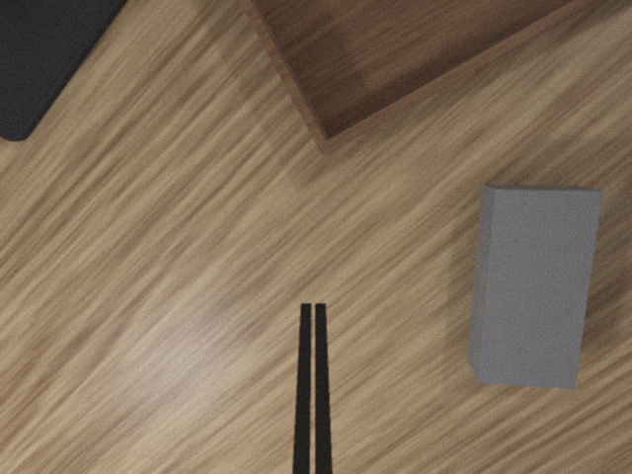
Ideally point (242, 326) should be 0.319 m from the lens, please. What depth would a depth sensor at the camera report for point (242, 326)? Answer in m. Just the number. 0.252
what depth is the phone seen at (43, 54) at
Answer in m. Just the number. 0.225
